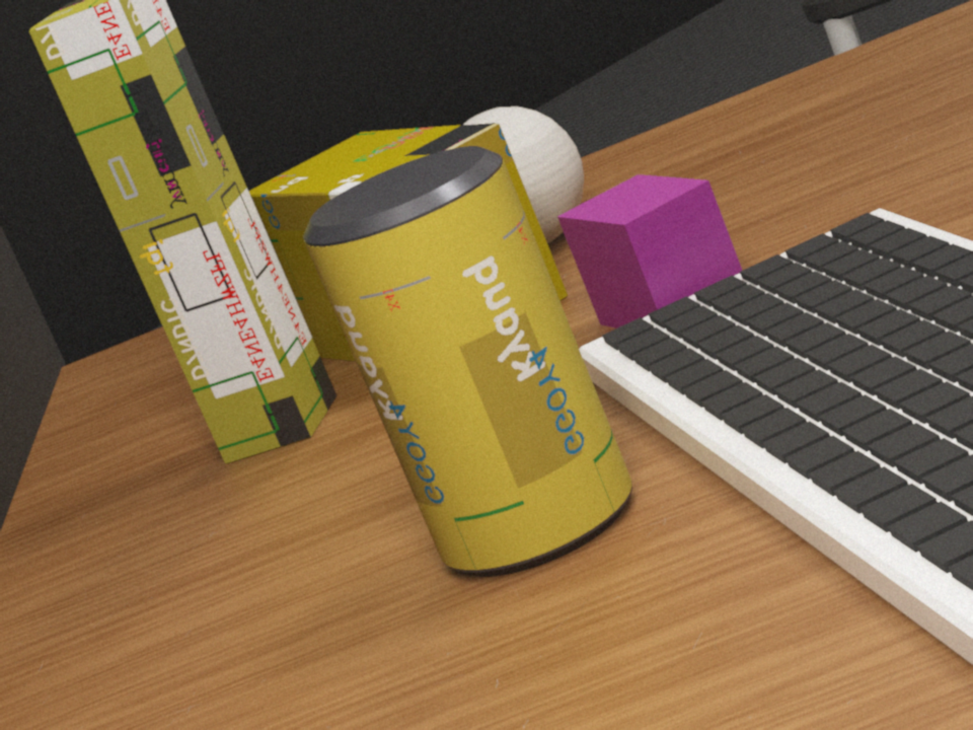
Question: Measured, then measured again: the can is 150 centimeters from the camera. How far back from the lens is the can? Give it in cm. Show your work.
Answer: Distance from the camera = 150.0 cm (as stated)
So the depth is 150.0 cm.
